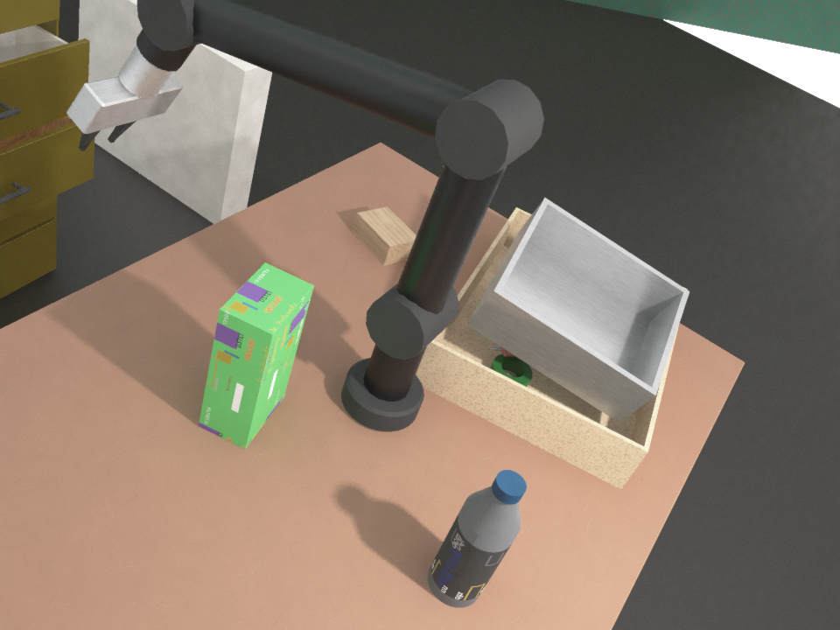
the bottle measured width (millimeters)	57
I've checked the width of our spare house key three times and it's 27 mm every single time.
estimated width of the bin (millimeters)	244
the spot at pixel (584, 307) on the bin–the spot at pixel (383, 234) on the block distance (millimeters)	318
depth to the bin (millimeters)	1171
